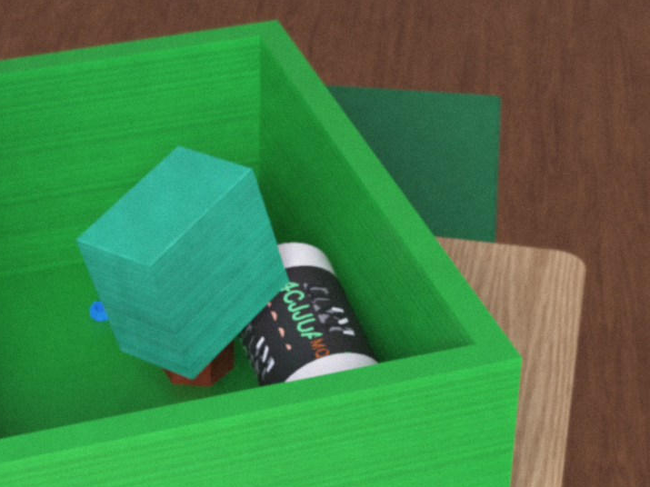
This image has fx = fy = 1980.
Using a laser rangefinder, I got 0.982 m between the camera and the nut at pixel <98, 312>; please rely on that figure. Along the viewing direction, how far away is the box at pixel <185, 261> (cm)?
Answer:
approximately 80.7 cm
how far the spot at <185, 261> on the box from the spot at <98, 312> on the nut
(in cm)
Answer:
approximately 18.6 cm
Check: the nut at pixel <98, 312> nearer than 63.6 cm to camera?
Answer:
nope
